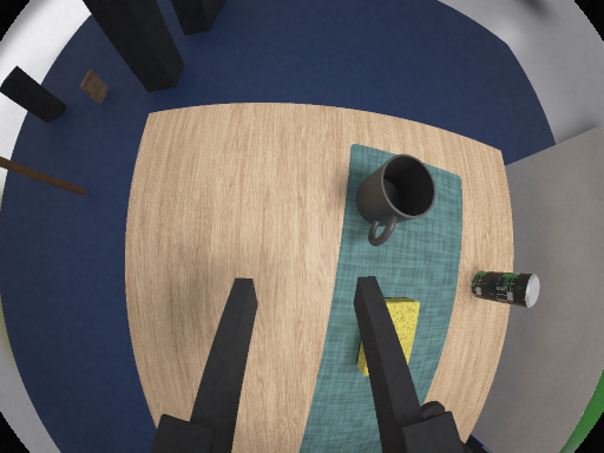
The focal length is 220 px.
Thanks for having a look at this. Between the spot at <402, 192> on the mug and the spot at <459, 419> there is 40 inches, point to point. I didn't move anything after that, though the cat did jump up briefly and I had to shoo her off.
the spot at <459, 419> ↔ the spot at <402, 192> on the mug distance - 40 inches
